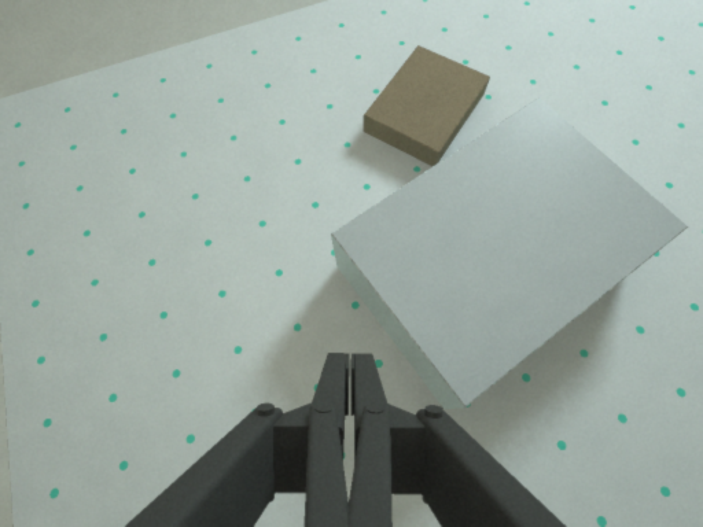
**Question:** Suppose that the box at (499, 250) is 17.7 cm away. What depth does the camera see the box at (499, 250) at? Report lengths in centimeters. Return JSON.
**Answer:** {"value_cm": 17.7}

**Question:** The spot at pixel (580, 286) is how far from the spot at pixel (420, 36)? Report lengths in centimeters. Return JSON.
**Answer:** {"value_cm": 21.1}

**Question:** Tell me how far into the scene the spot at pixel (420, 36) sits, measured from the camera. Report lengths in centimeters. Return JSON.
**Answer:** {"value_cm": 28.4}

